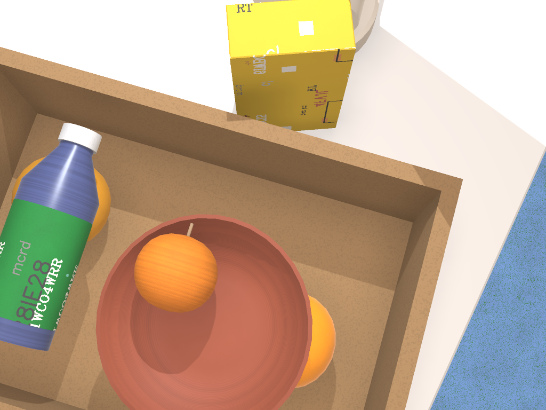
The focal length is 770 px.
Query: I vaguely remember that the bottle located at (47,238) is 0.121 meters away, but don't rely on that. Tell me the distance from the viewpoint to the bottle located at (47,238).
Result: It's roughly 0.543 meters from the lens.
